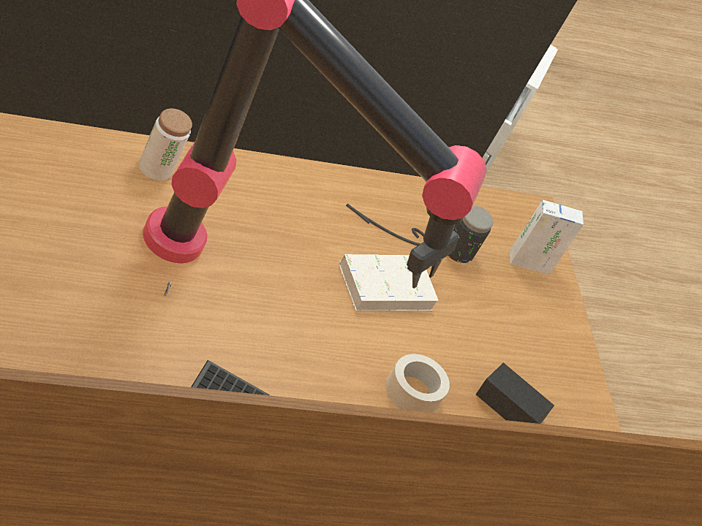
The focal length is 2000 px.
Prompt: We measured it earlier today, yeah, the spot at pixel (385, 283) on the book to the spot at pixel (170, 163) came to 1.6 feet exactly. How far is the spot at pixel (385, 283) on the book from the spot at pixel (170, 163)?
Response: Straight line: 1.6 feet.

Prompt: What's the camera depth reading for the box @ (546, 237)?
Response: The camera is 13.6 feet from the box @ (546, 237).

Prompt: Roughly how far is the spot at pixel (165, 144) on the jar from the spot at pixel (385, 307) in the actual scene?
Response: I get 1.8 feet.

